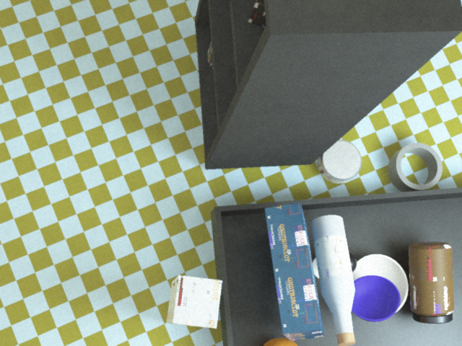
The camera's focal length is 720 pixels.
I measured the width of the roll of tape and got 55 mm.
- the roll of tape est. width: 55 mm
